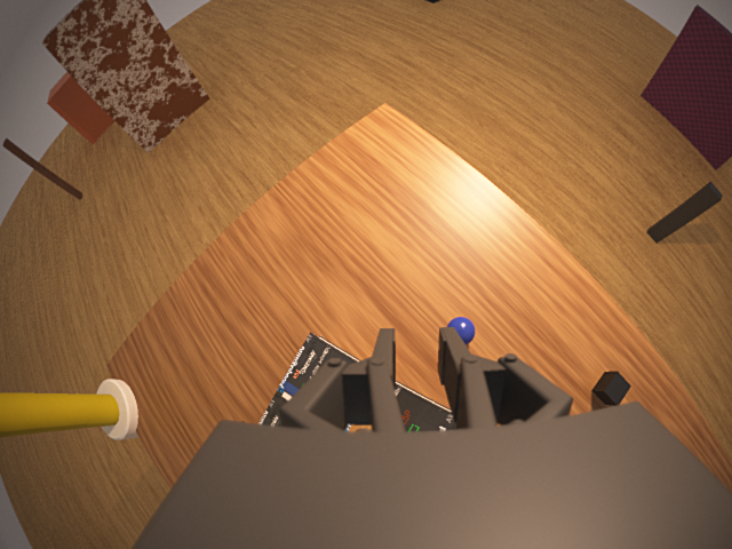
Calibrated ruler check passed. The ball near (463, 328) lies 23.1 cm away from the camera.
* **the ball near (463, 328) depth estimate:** 23.1 cm
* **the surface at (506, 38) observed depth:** 133.8 cm
